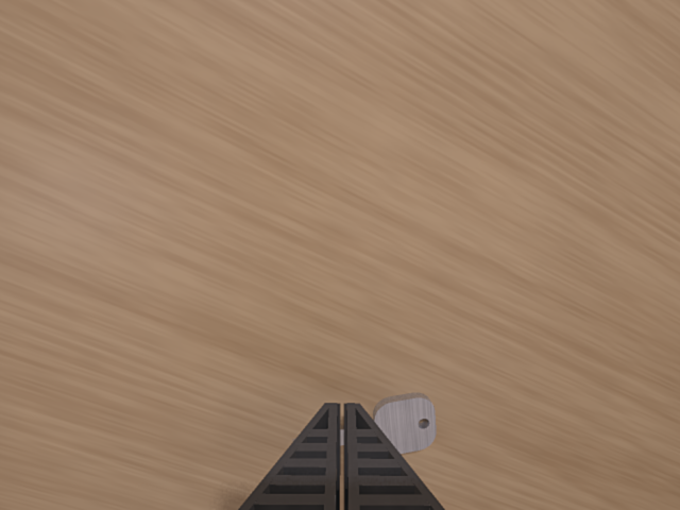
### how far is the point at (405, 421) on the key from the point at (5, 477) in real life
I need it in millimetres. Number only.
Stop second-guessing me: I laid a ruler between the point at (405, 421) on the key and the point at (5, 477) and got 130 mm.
130

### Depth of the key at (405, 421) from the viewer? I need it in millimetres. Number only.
134

